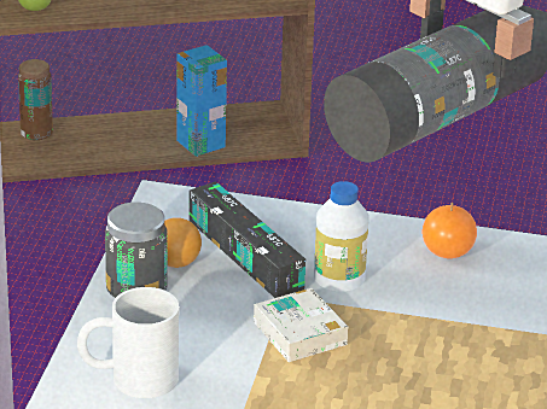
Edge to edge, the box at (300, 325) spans 0.3 feet.
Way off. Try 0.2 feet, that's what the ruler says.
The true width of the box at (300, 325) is 0.2 feet.
